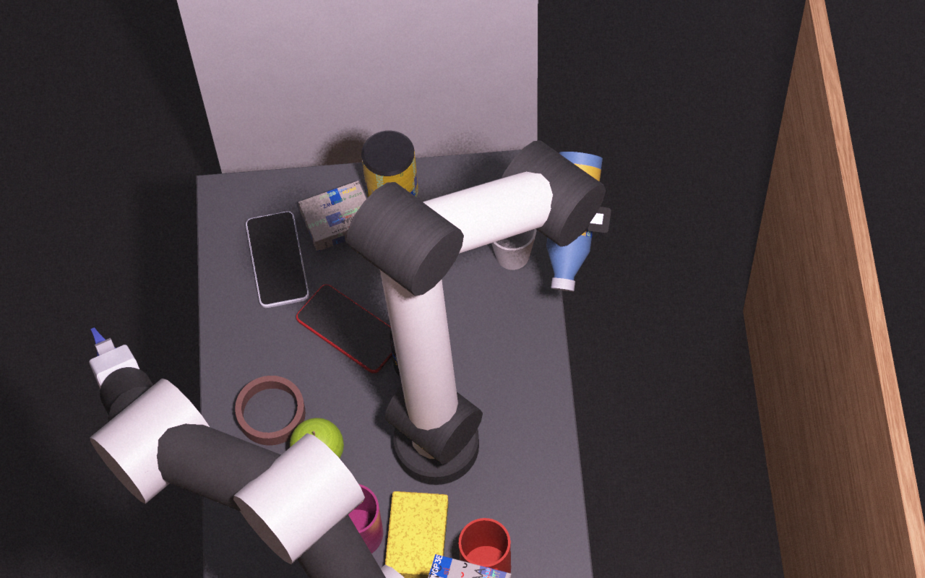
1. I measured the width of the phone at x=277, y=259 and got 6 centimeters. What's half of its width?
It works out to 3 centimeters.
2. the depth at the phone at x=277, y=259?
256 centimeters from the camera.
